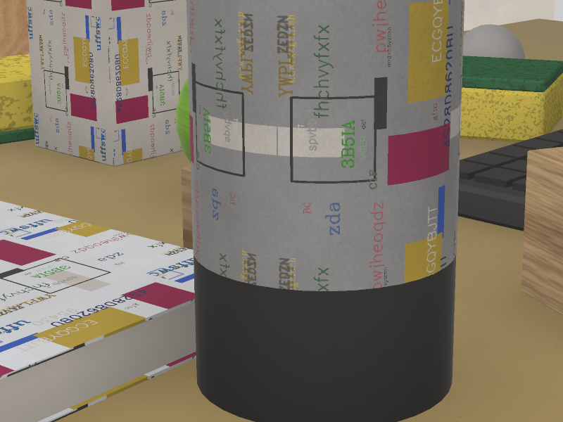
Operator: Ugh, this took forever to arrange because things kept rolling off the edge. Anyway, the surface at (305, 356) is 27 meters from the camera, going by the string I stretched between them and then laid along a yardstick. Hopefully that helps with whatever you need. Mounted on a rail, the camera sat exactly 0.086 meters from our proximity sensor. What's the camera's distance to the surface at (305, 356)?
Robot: That 27 meters doesn't fit this picture. I'd estimate 0.351 meters.
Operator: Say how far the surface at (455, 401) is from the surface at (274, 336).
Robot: Around 0.06 meters.
